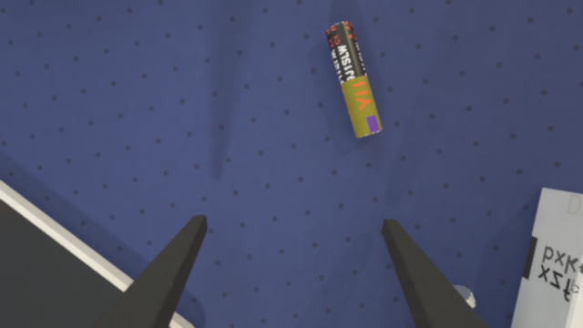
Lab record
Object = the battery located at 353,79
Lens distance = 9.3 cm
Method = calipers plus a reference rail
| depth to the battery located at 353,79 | 9.3 cm |
